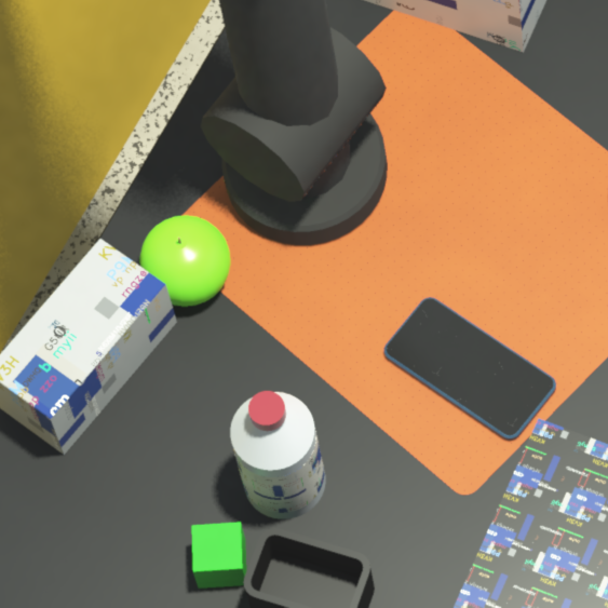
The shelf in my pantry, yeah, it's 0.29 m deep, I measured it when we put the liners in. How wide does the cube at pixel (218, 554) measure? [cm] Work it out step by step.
Distance ~ 318.3 cm
Endpoints: (192, 556), (245, 553)
Size in pixels = sqrt((245 - 192)**2 + (556 - 553)**2) = 53 px
Focal length ~ 3830 px
Actual size = distance * size in pixels / focal length = 318.3 * 53 / 3830 = 4.4 cm
